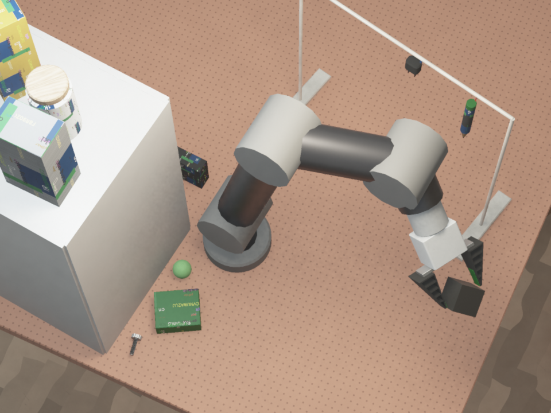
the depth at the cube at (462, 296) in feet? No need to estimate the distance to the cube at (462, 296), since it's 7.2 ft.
7.2
